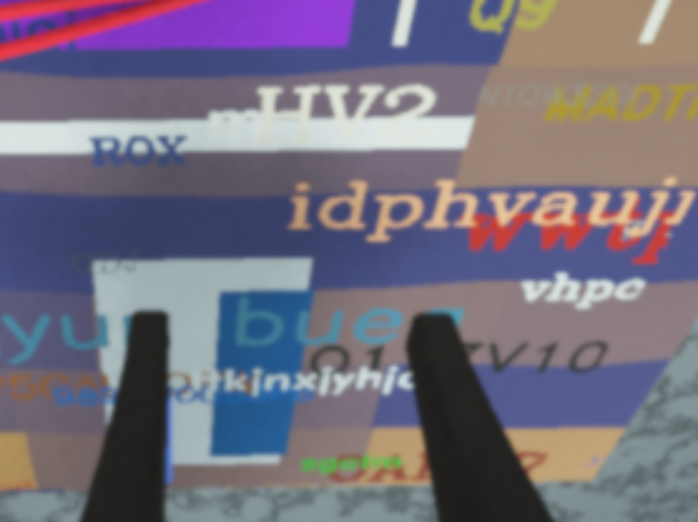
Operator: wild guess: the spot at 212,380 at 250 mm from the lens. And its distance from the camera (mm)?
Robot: 309 mm
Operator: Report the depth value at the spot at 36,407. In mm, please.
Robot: 305 mm
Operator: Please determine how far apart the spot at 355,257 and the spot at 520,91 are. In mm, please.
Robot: 71 mm
